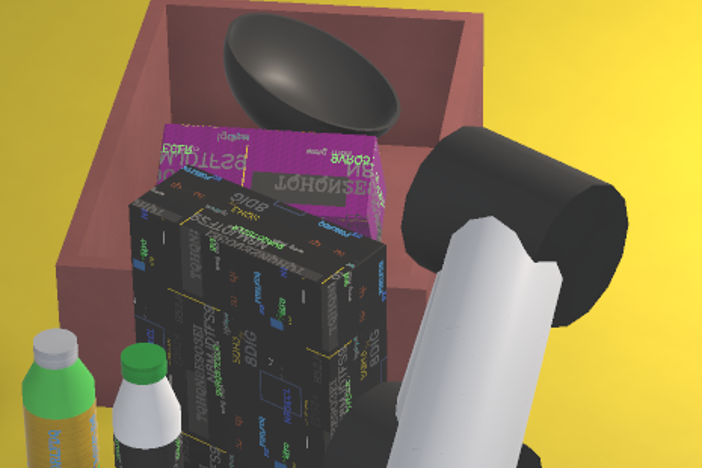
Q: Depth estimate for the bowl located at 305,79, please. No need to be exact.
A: I'd say 2.8 m.
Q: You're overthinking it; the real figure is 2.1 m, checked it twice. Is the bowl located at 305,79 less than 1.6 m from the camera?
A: No
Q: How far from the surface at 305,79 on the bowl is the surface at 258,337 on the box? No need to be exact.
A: I get 0.3 m.
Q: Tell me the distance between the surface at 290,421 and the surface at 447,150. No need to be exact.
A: 0.2 m
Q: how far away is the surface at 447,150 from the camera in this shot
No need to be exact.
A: The camera is 1.7 m from the surface at 447,150.
